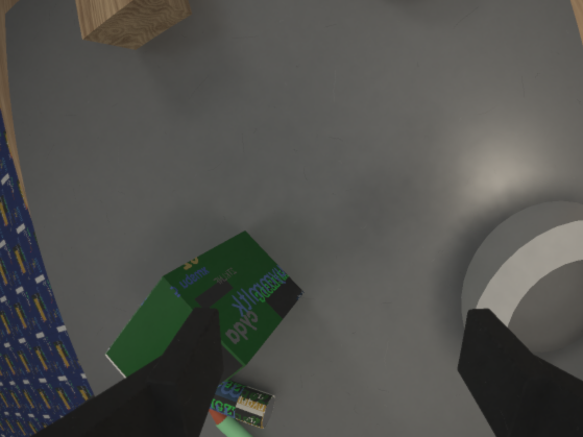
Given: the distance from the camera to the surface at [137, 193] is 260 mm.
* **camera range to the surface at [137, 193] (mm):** 260
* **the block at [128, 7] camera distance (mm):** 182
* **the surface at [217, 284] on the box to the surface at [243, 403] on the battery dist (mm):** 110
